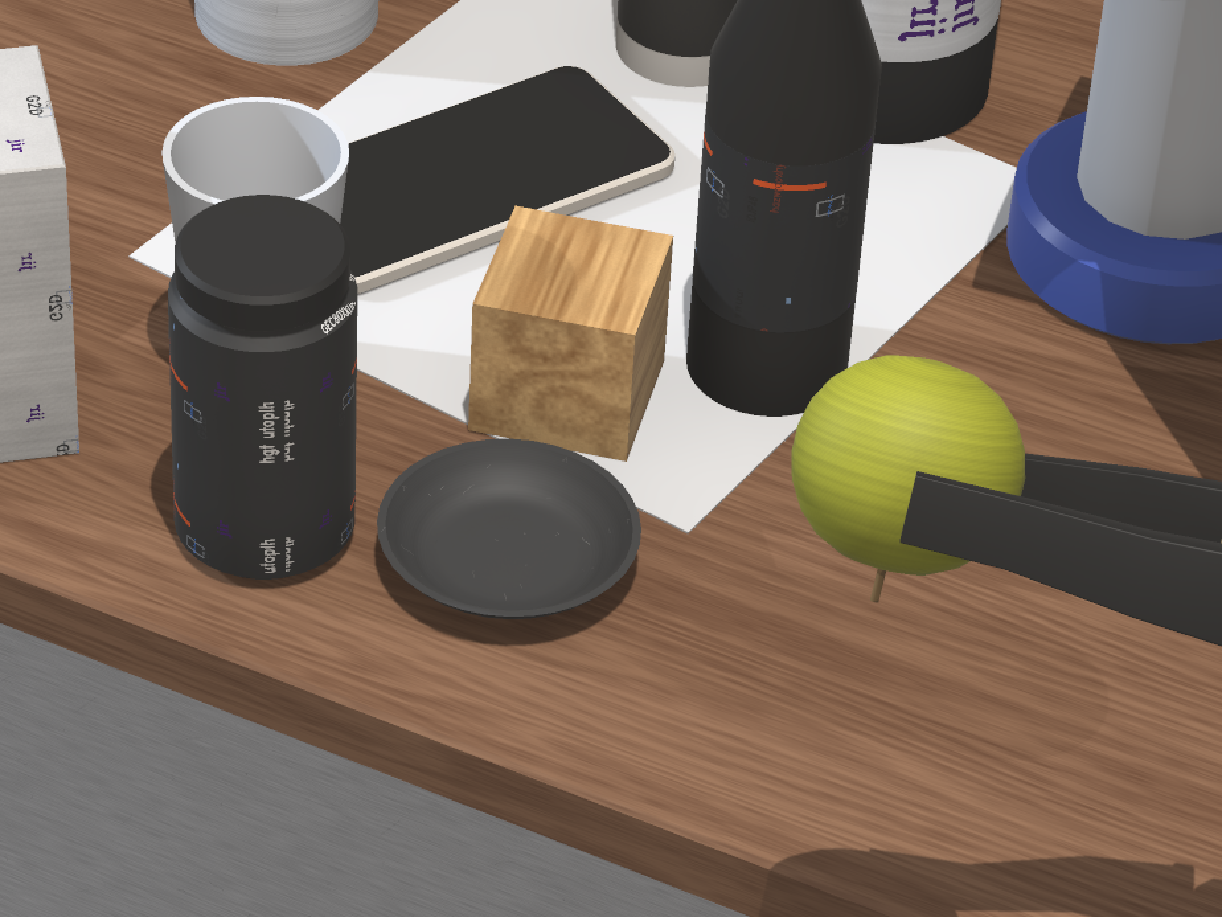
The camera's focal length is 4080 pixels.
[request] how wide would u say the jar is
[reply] 0.06m
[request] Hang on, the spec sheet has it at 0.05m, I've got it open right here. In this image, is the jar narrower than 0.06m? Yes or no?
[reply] yes
